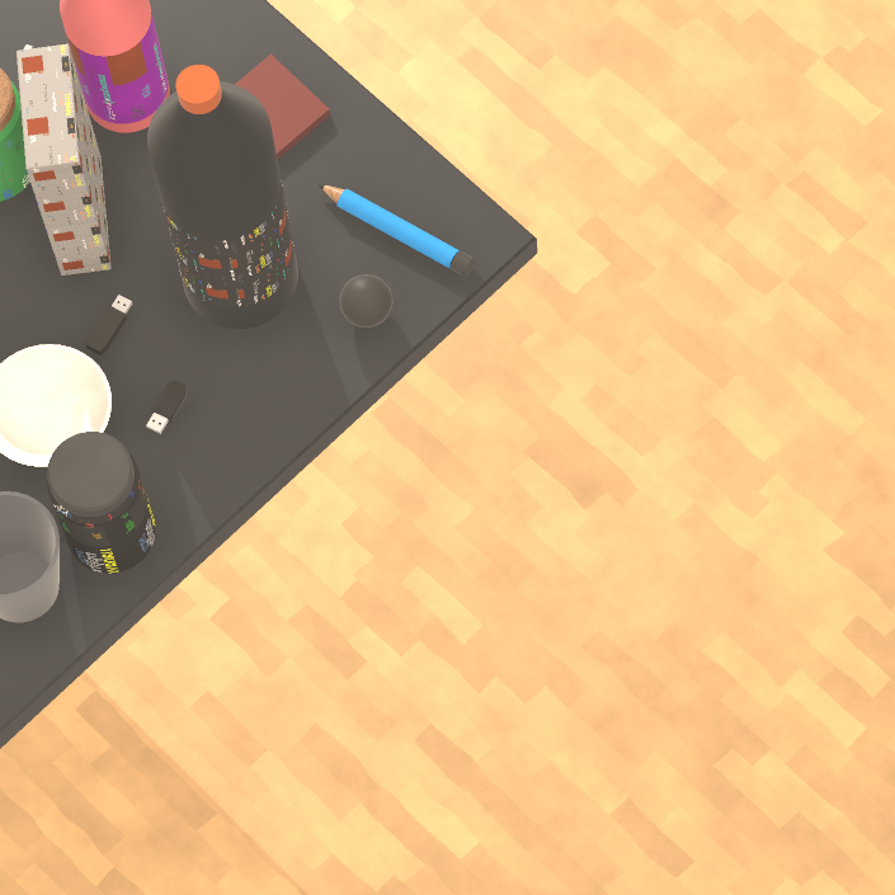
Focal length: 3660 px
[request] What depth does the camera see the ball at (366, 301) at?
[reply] That's 272 cm.
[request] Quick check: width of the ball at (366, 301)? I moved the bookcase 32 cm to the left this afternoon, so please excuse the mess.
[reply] 4 cm, roughly.
